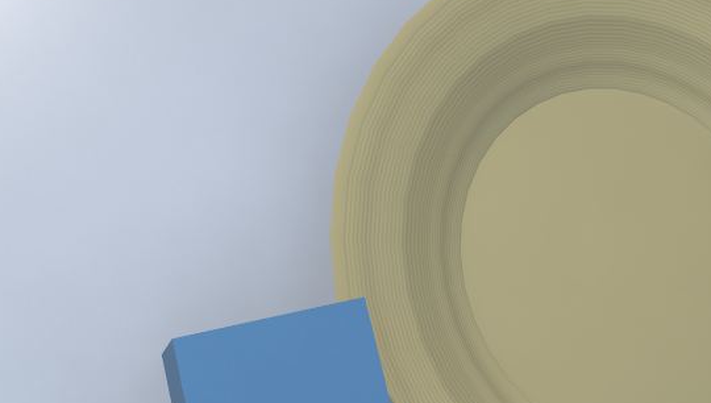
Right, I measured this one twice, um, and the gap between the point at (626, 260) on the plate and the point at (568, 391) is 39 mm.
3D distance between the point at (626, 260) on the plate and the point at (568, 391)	39 mm
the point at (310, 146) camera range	211 mm
